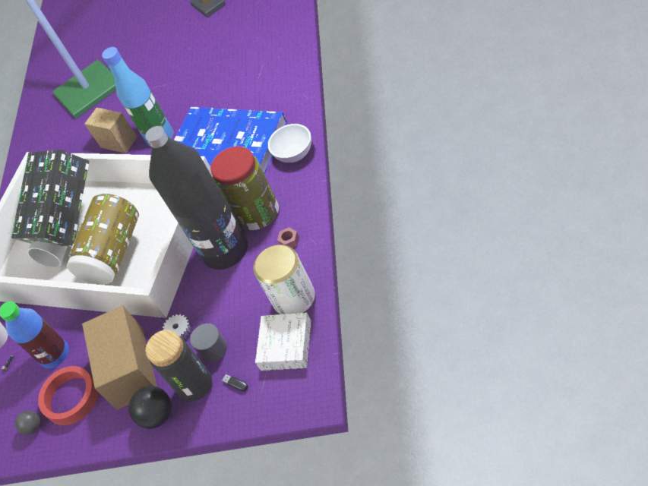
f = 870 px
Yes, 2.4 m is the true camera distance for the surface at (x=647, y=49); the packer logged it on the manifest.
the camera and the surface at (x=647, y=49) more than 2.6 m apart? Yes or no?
no
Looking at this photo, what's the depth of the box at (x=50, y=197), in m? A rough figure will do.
1.3
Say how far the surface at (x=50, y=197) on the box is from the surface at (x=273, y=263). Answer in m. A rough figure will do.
0.4
